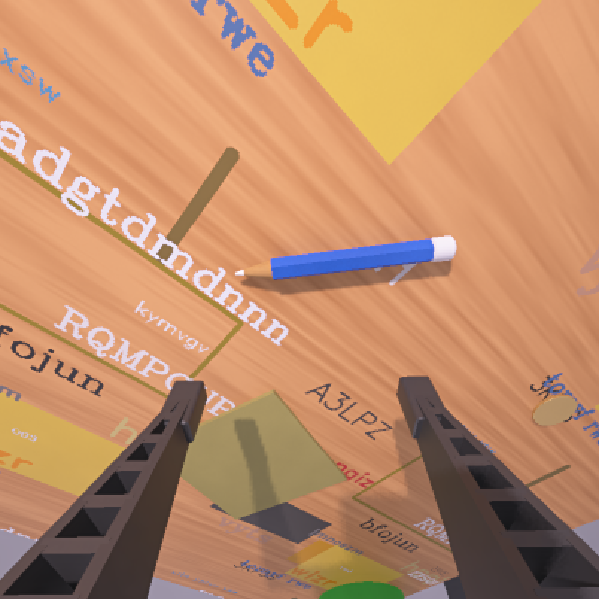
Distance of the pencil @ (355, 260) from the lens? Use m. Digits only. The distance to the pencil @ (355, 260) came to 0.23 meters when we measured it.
0.23
